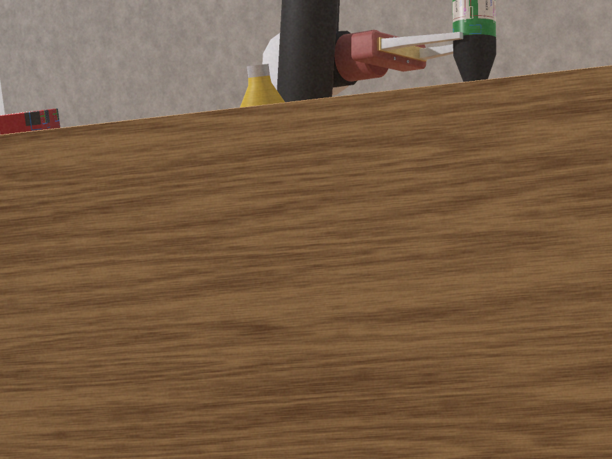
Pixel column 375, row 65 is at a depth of 207cm.
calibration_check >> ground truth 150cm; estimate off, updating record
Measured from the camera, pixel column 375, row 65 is 150cm away.
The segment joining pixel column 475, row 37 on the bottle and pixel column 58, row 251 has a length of 59cm.
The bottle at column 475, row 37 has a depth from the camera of 141cm.
